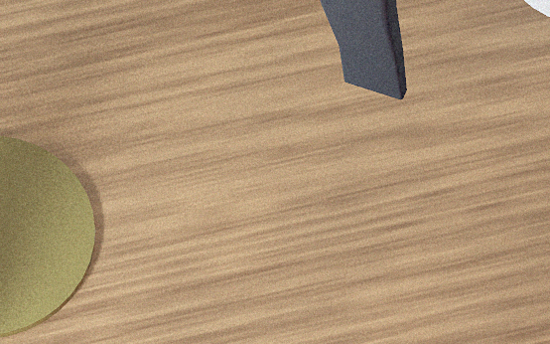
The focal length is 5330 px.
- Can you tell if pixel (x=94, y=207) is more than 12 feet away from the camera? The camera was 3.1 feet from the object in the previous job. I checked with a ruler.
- no
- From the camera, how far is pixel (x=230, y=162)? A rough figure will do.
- approximately 7 feet
